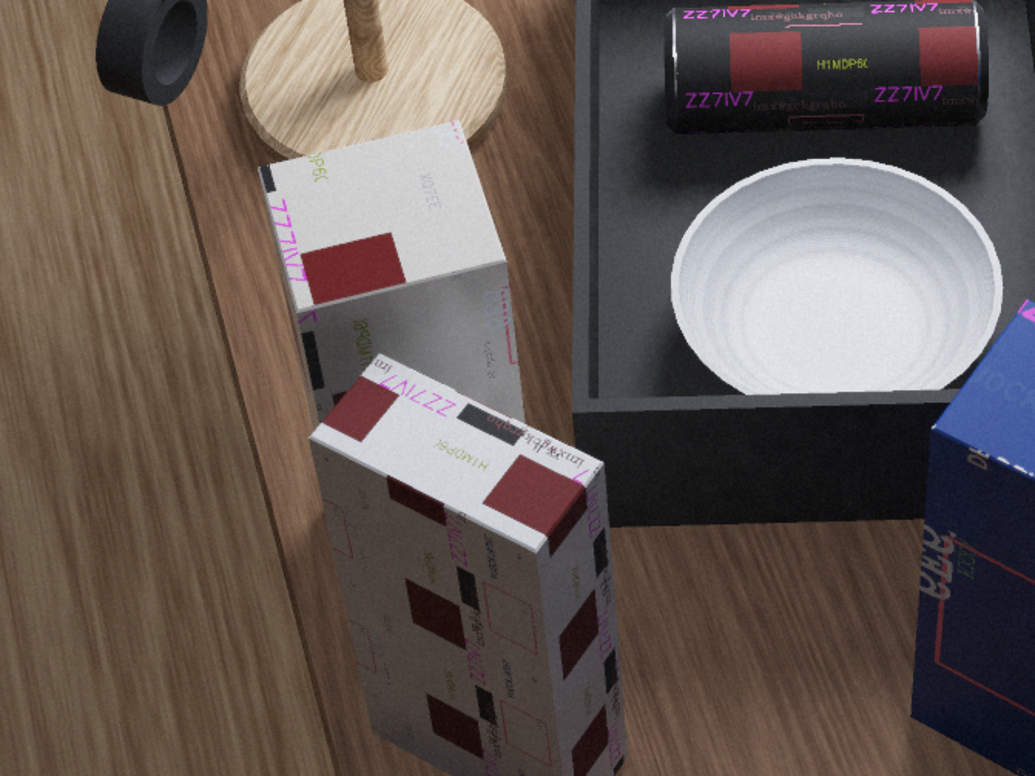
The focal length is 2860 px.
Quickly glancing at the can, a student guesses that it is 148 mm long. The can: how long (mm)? 133 mm
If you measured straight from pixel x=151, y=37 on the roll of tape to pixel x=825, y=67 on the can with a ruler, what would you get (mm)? 296 mm
